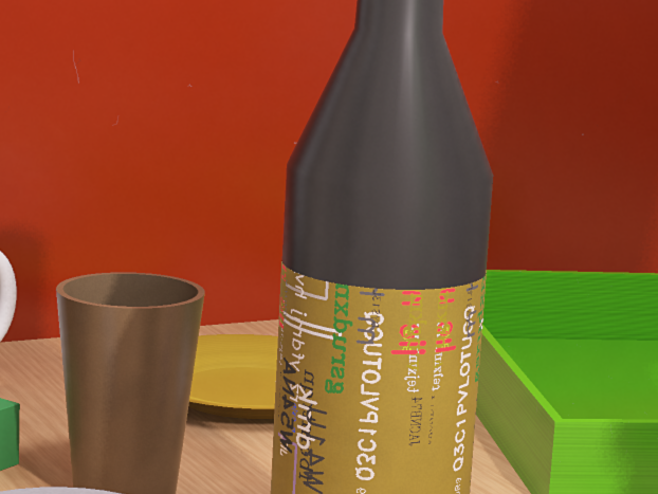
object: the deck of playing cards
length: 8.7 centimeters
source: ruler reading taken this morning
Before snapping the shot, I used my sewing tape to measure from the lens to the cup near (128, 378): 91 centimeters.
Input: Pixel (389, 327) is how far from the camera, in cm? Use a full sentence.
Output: The depth of pixel (389, 327) is 72.2 cm.
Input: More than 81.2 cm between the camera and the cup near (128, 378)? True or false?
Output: True
